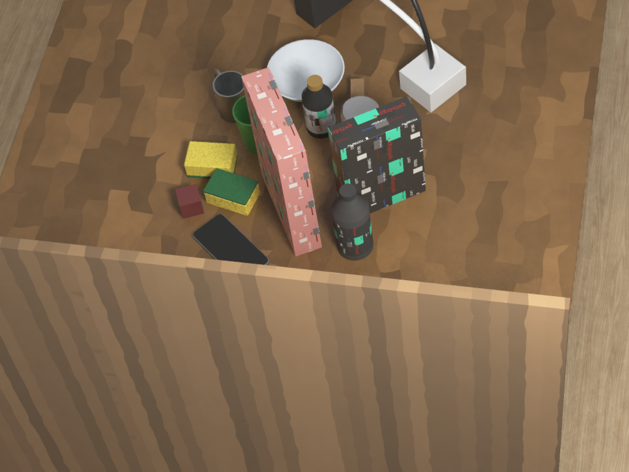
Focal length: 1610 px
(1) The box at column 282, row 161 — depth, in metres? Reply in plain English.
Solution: Estimated at 2.77 m.
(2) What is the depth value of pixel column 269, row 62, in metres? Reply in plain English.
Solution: 3.23 m or so.
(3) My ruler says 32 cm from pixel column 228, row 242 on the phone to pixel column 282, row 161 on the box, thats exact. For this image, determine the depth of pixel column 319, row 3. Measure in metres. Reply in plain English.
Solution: Depth: 3.28 m.
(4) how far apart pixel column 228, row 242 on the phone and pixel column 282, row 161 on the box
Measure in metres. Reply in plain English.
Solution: Straight line: 0.32 m.
